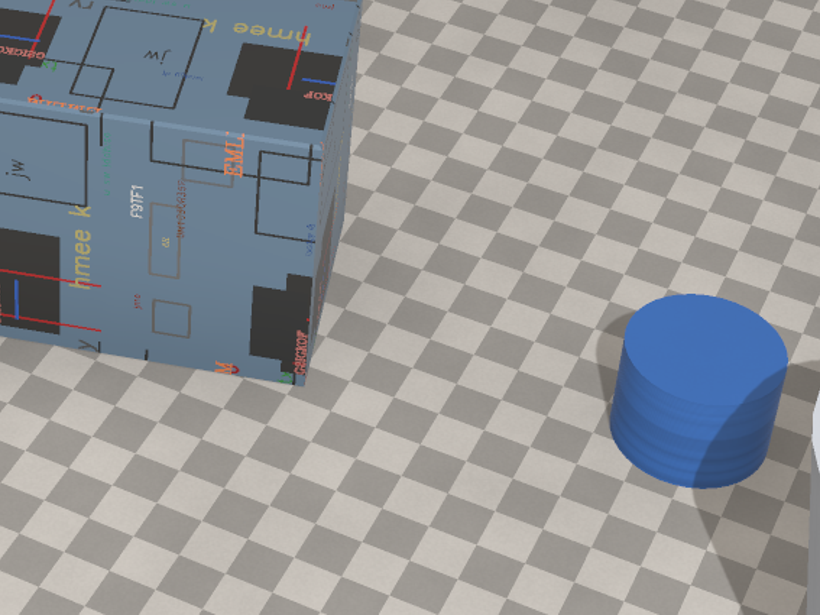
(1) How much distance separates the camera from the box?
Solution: 572 mm.
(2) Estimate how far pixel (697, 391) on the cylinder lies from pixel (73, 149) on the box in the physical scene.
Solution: 154 mm.
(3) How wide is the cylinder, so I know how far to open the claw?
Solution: 37 mm.
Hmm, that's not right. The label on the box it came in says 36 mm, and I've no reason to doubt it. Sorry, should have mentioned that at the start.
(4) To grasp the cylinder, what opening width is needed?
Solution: 36 mm.
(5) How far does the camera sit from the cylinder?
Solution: 554 mm.
